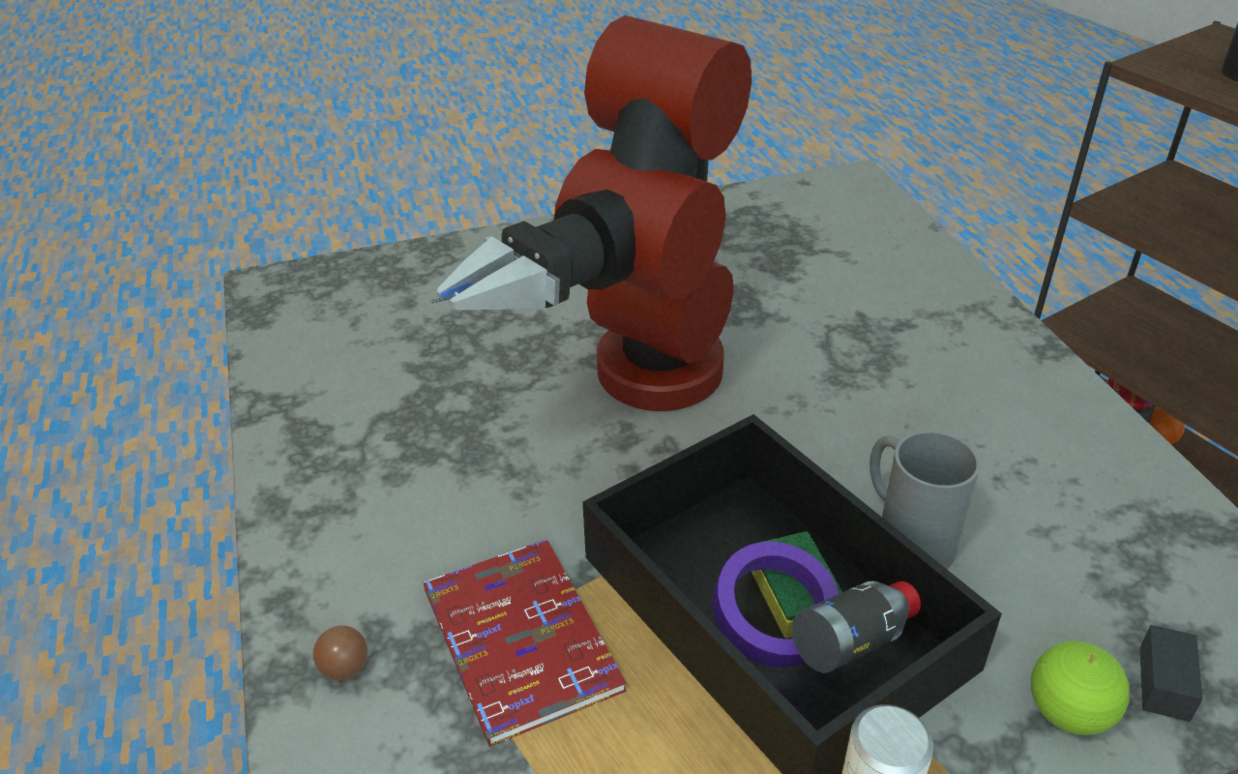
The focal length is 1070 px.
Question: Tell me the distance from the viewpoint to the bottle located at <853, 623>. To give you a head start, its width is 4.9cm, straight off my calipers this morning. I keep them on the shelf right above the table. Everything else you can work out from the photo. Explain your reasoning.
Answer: Physical size = 4.9 cm, as given
Opposite edges: (843, 592), (871, 651)
Size in pixels = sqrt((871 - 843)^2 + (651 - 592)^2) = 65 px
Distance from the camera = focal length * physical size / size in pixels = 1070 * 4.9 / 65 = 80.7 cm
